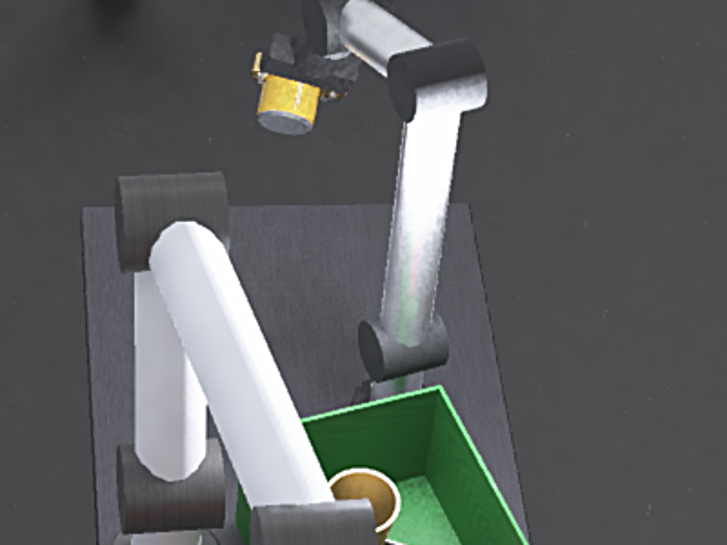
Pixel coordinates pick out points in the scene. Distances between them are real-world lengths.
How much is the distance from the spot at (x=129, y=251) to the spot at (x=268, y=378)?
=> approx. 0.24 meters
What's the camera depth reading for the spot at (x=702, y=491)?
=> approx. 4.51 meters
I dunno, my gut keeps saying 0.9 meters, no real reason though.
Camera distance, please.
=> approx. 4.51 meters
